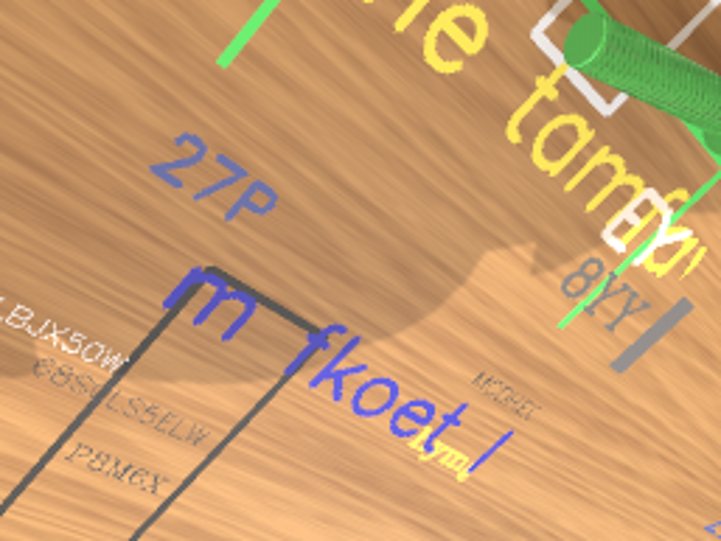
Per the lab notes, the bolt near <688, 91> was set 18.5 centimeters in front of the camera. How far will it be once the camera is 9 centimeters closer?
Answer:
That would be 9.5 centimeters.
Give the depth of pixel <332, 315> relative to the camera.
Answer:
The camera is 20.5 centimeters from pixel <332, 315>.
